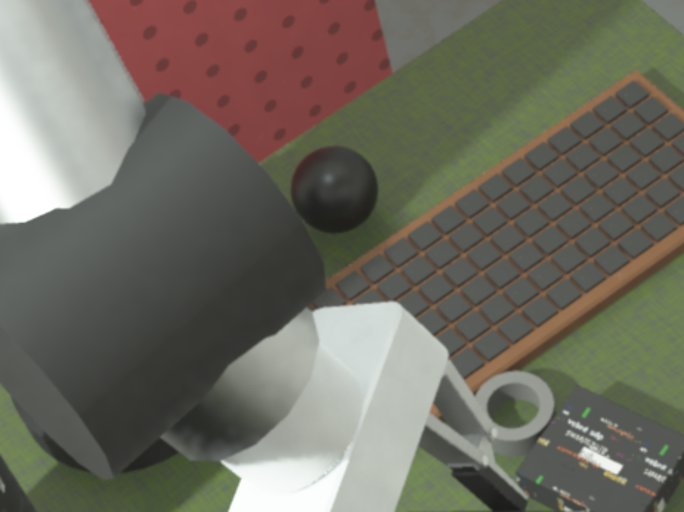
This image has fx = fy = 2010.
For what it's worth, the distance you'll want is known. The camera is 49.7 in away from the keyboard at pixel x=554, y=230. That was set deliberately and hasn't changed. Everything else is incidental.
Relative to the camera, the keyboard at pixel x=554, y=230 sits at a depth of 49.7 in.
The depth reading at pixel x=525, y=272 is 49.2 in.
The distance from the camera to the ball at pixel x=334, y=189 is 50 in.
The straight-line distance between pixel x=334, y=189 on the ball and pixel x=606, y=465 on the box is 10.2 in.
